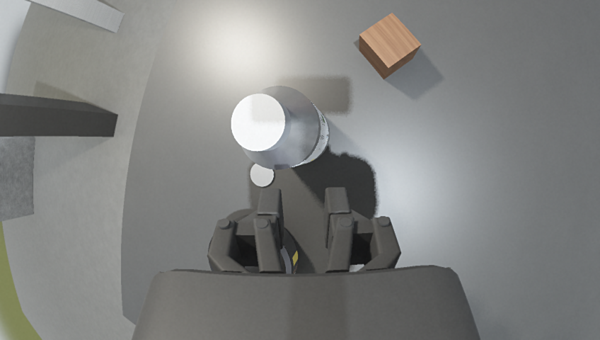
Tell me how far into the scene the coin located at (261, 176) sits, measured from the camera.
24.9 cm
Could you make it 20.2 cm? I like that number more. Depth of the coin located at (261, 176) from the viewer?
24.9 cm
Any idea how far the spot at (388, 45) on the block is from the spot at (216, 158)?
19.4 cm
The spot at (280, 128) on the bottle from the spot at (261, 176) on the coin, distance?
12.5 cm
